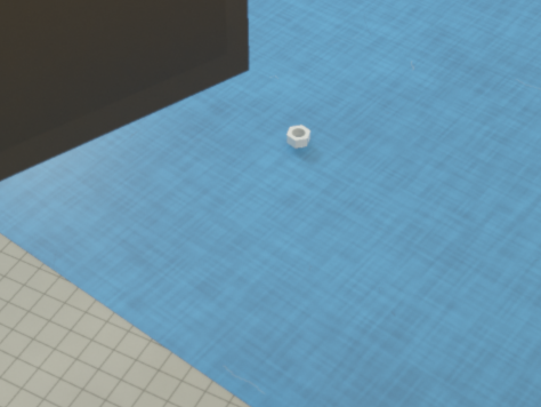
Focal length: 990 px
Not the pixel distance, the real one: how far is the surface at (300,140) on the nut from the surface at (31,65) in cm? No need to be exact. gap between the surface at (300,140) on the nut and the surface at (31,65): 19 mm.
That 19 mm doesn't fit this picture. I'd estimate 19 cm.
